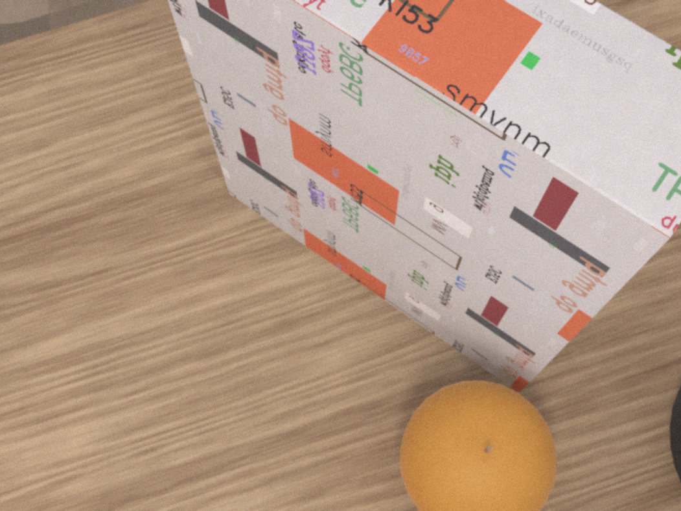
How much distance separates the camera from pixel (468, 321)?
About 50.8 cm
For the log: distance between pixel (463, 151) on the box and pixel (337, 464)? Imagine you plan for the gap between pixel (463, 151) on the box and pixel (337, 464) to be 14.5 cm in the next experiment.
About 26.5 cm
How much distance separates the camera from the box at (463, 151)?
About 34.1 cm
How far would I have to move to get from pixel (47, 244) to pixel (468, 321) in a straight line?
About 25.8 cm
